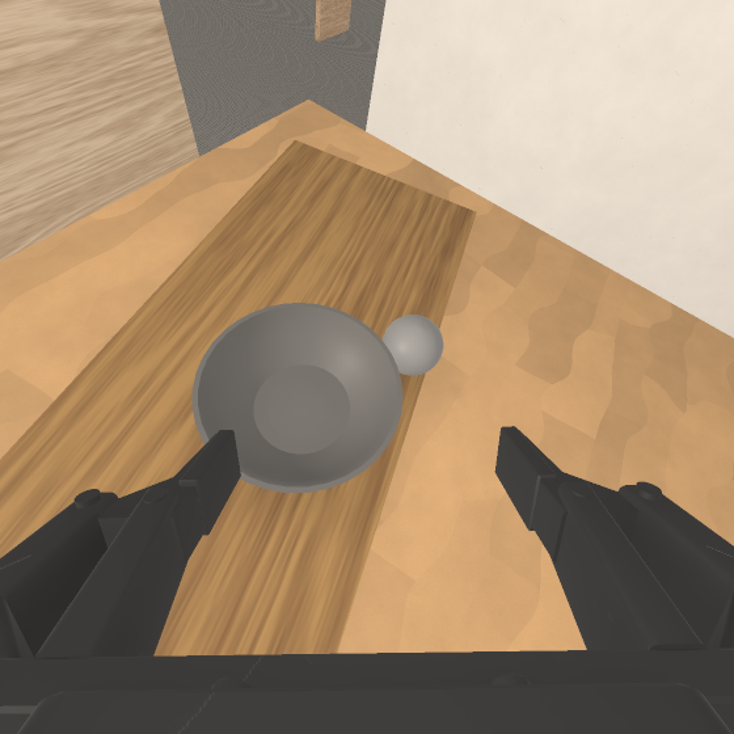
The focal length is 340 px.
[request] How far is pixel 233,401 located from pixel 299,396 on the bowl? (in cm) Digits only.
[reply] 4.3
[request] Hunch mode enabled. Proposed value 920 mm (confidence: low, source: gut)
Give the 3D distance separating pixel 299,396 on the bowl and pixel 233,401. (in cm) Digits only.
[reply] 4.3
